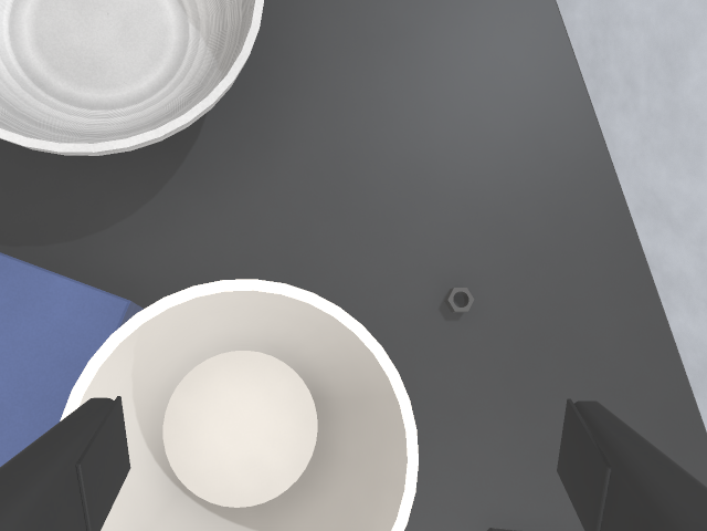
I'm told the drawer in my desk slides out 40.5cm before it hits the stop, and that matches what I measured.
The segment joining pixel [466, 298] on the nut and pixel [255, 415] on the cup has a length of 9.6cm.
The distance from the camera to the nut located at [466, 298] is 26.4cm.
